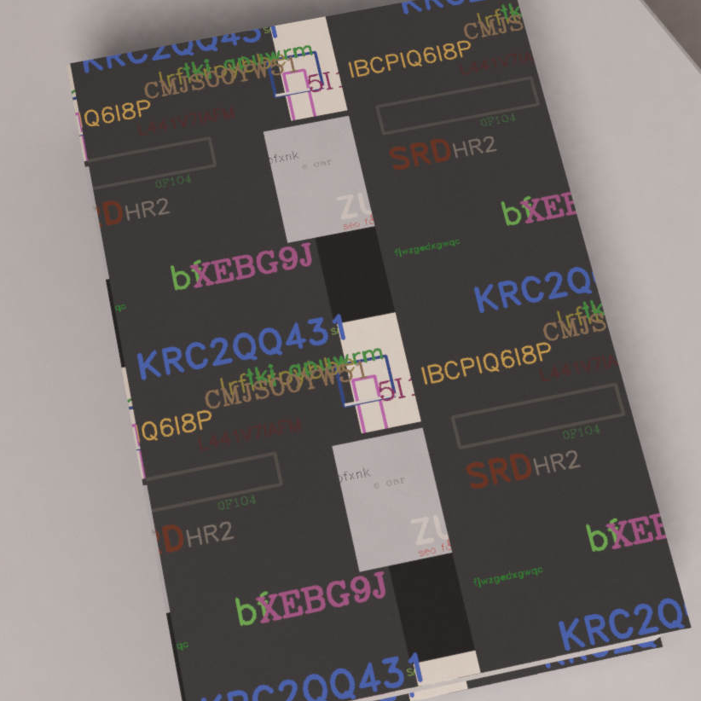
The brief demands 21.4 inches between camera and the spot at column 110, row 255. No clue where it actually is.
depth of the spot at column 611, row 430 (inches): 15.7
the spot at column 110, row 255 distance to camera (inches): 16.1
